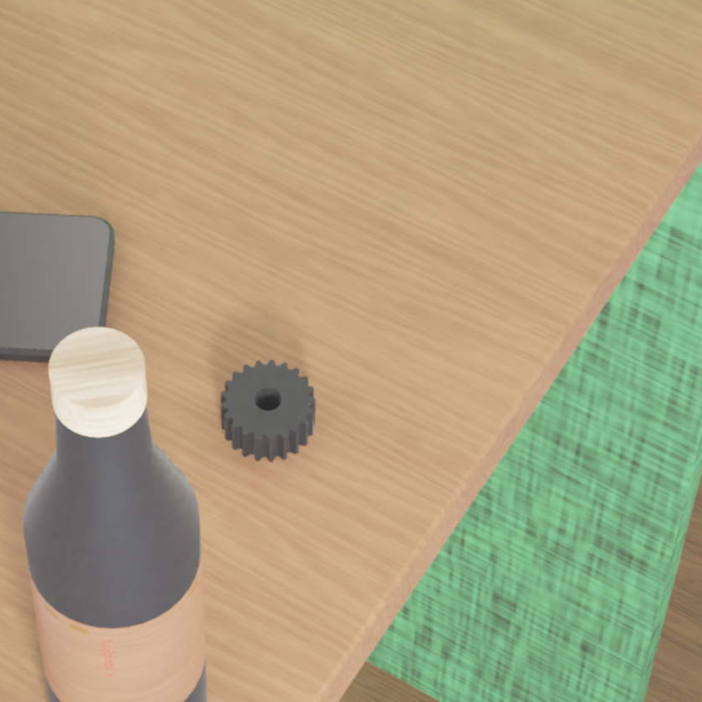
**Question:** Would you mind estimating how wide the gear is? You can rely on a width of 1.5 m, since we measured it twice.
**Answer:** It looks closer to 1.5 inches, so I'd double-check that 1.5 m.

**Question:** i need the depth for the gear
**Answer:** 43.8 inches

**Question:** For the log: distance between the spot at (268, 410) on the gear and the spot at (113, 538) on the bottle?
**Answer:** 9 inches

